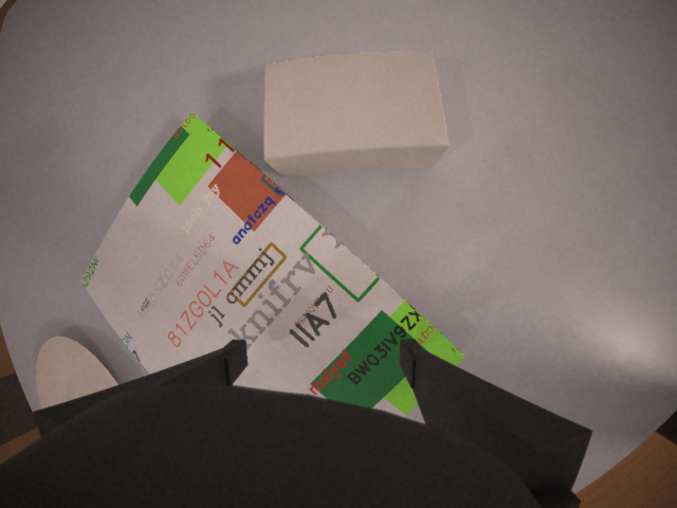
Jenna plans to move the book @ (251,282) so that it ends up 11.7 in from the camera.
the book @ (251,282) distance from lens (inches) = 6.8
